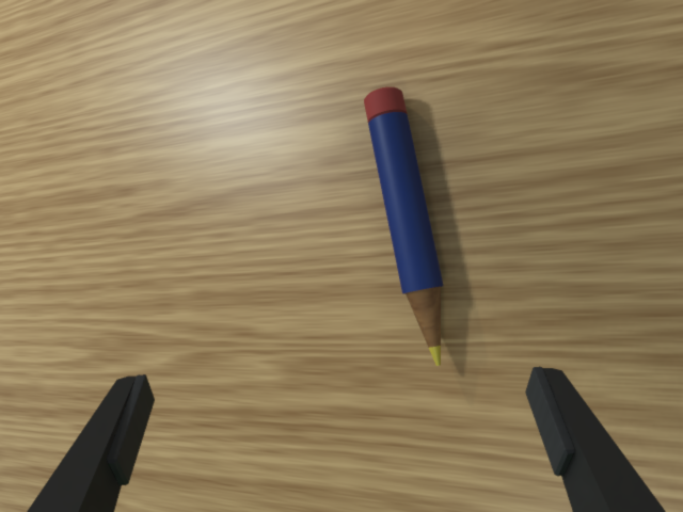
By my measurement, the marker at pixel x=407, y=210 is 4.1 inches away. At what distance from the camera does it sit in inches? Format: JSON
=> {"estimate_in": 4.1}
